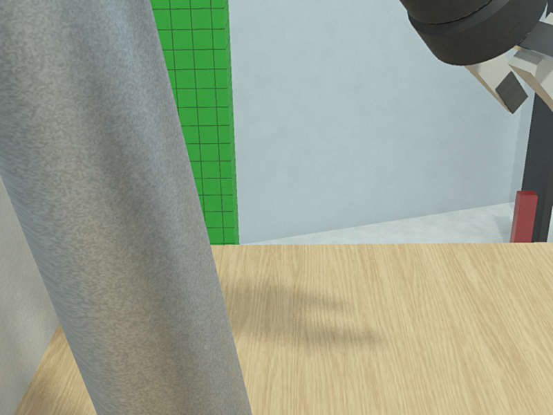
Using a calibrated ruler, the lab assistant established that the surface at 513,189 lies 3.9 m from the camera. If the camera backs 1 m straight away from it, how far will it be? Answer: 4.9 m
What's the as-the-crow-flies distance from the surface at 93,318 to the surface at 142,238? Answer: 0.057 m
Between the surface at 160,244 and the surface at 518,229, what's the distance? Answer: 3.164 m
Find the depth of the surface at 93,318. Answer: 0.391 m
